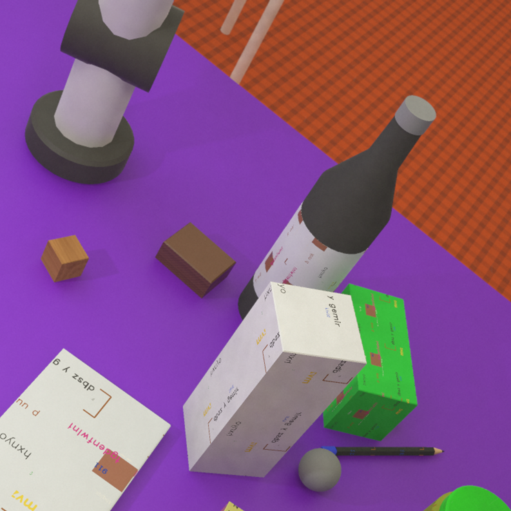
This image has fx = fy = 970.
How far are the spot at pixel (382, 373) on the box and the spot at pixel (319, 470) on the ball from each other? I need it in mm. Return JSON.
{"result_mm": 118}
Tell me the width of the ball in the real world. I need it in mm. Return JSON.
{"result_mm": 38}
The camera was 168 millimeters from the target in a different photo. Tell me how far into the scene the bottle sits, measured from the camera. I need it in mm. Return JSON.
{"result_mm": 871}
